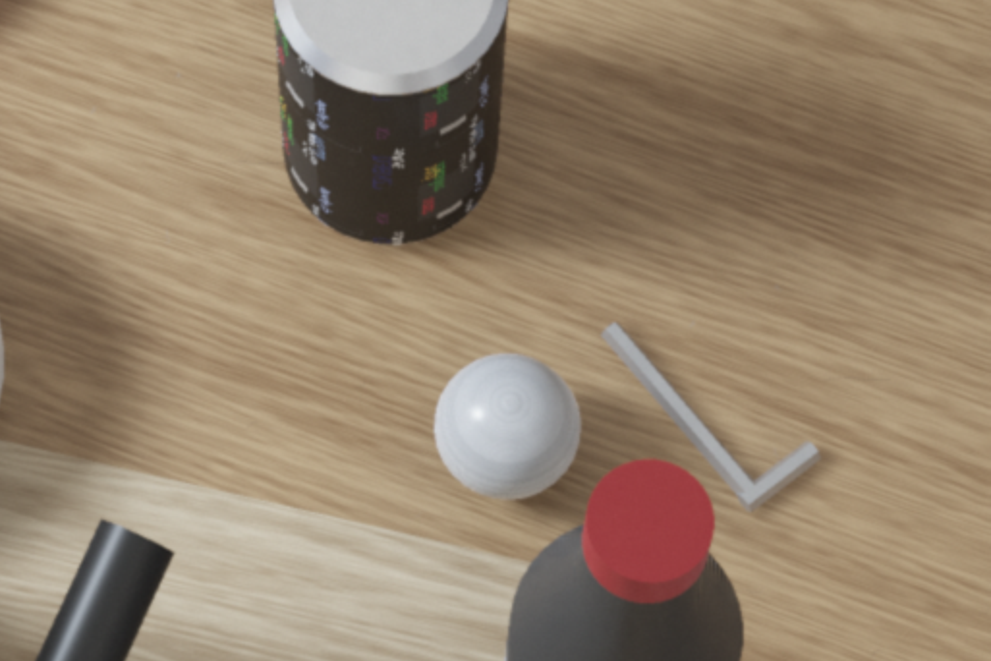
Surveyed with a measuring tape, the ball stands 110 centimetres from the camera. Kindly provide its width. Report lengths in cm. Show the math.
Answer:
Depth = 110.0 cm, as given
Opposite edges: (456, 477), (558, 375)
Apparent size = sqrt((558 - 456)**2 + (477 - 375)**2) = 144 px
Focal length ~ 3790 px
Physical size = depth * apparent size / focal length = 110.0 * 144 / 3790 = 4.2 cm
